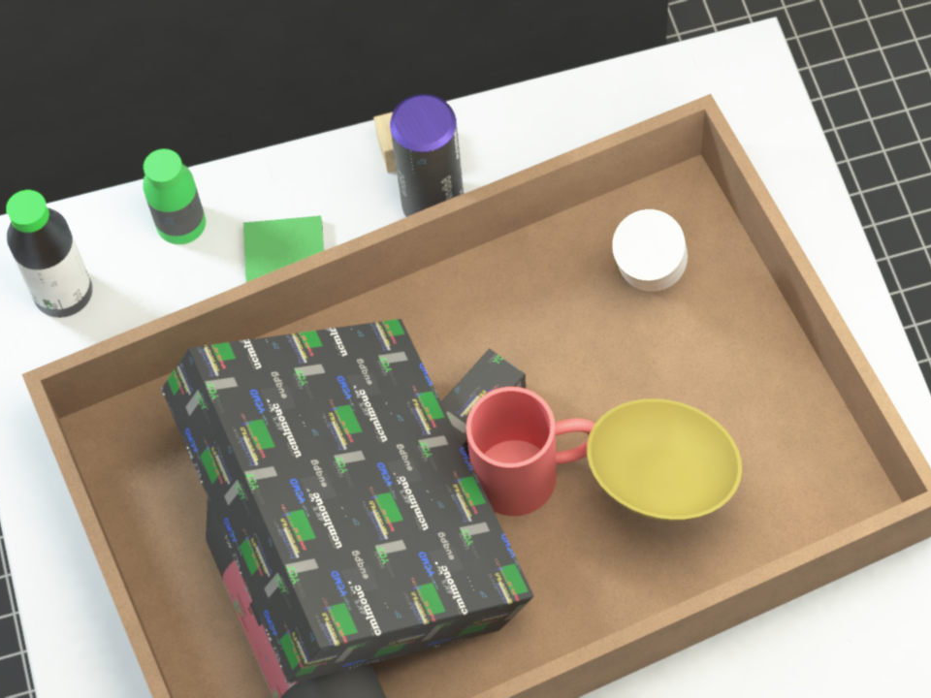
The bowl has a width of 0.12 m.
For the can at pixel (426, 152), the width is 0.05 m.
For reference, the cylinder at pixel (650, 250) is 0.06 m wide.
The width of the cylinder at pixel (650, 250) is 0.06 m.
